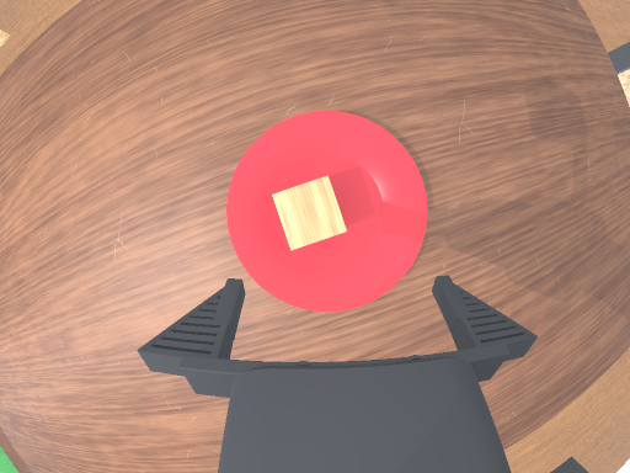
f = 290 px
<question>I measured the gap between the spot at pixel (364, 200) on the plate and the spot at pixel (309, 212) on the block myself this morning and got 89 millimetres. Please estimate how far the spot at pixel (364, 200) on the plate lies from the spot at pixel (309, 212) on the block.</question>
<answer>89 millimetres</answer>
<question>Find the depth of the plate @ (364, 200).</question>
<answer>334 millimetres from the camera.</answer>
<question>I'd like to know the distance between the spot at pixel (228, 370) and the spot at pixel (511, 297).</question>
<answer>It comes to 412 millimetres.</answer>
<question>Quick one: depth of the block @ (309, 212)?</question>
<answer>The camera is 276 millimetres from the block @ (309, 212).</answer>
